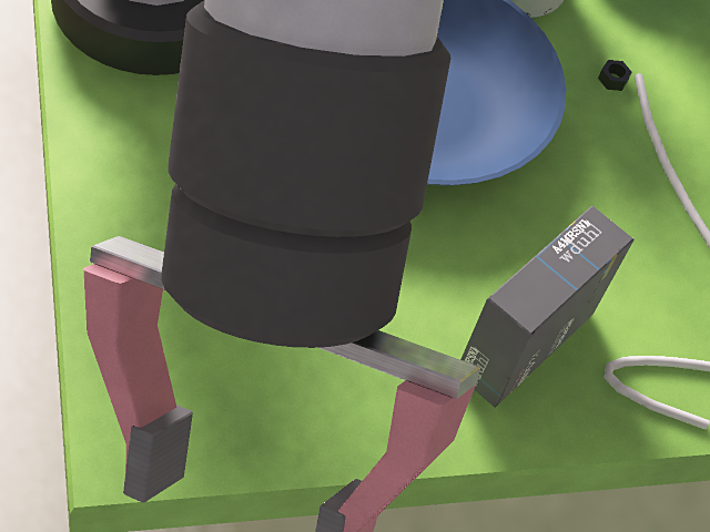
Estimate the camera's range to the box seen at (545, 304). 70.1 cm
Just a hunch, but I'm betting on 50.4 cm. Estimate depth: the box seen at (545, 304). 70.1 cm
